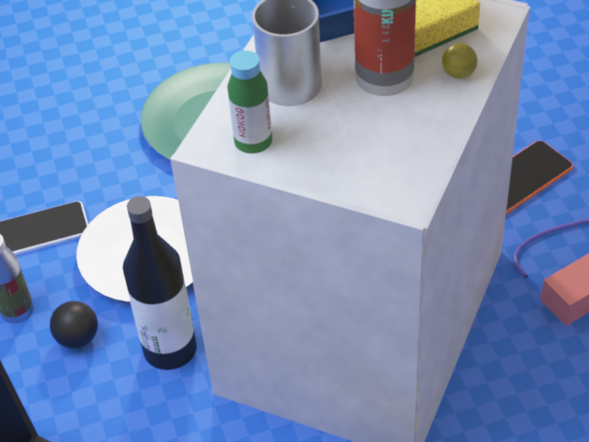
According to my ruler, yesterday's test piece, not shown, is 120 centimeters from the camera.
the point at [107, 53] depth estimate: 217 centimeters
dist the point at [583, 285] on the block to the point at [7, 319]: 82 centimeters
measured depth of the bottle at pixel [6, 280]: 172 centimeters
